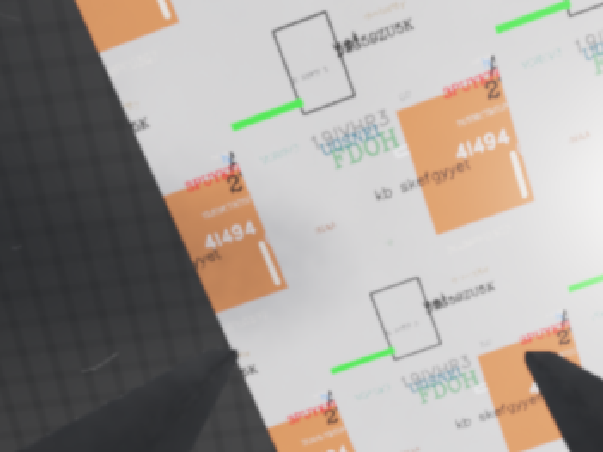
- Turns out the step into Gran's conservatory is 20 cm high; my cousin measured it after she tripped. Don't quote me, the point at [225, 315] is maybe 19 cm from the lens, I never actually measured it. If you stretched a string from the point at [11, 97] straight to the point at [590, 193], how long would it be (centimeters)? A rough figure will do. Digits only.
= 21
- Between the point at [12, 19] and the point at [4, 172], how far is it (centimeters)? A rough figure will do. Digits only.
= 5
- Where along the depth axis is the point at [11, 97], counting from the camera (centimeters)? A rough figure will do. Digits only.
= 22
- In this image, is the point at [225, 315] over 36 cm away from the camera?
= No.
